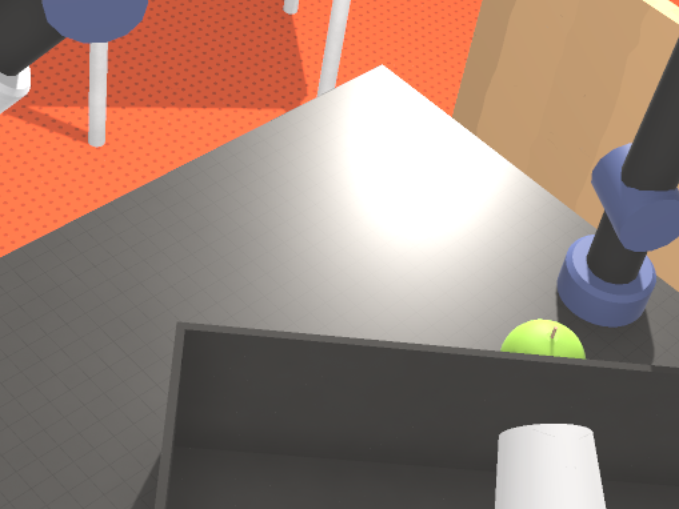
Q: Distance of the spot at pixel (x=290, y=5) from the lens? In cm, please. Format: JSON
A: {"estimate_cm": 266.9}
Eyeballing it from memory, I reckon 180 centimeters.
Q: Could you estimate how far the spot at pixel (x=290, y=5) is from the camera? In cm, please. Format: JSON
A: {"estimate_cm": 266.9}
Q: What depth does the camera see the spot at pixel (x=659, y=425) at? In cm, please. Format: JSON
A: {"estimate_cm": 87.7}
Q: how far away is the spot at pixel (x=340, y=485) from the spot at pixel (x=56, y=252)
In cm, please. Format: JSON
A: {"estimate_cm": 27.3}
